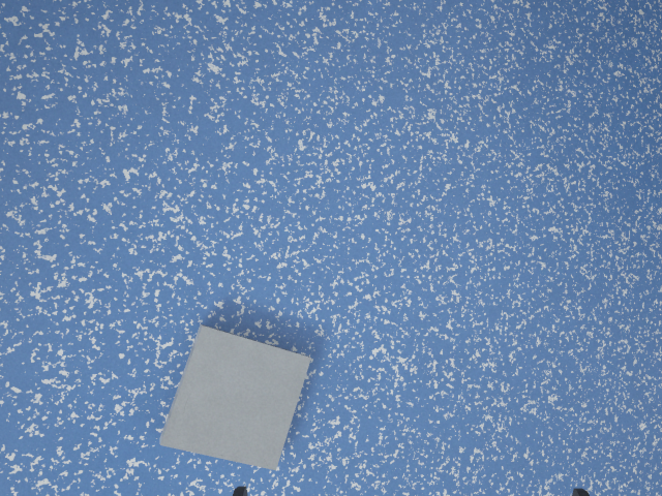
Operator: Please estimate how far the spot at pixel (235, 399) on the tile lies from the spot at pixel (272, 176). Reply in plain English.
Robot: Measured point to point, the spot at pixel (235, 399) on the tile and the spot at pixel (272, 176) are 9.3 centimetres apart.
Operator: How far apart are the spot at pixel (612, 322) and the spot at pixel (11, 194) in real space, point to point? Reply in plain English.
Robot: Measured in 3D, the distance from the spot at pixel (612, 322) to the spot at pixel (11, 194) is 28.9 centimetres.
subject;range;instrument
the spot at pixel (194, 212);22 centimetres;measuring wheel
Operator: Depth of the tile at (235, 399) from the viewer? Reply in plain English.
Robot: The tile at (235, 399) is at a depth of 21.2 centimetres.
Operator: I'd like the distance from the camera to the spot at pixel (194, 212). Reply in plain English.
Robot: The z-distance from the camera to the spot at pixel (194, 212) is 22 centimetres.
